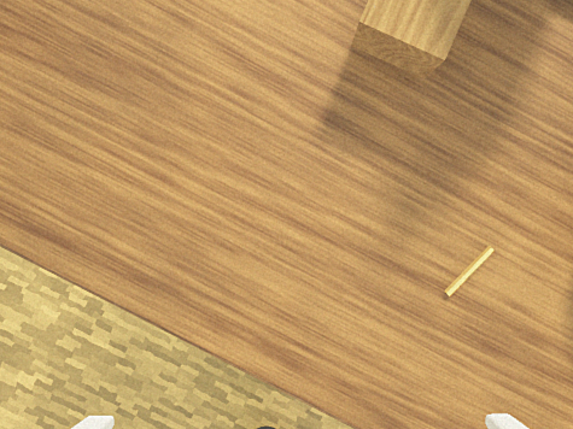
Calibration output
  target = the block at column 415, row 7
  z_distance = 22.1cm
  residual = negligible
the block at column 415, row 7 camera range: 22.1cm.
